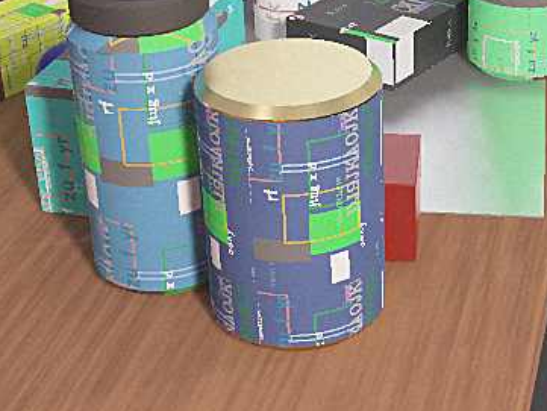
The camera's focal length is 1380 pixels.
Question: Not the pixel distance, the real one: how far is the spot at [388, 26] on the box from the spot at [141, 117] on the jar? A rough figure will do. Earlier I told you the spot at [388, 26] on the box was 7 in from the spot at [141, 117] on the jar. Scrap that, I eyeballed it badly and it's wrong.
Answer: about 10 in

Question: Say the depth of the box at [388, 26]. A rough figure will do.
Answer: about 31 in

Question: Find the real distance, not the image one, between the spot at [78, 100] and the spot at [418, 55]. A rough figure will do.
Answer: about 11 in

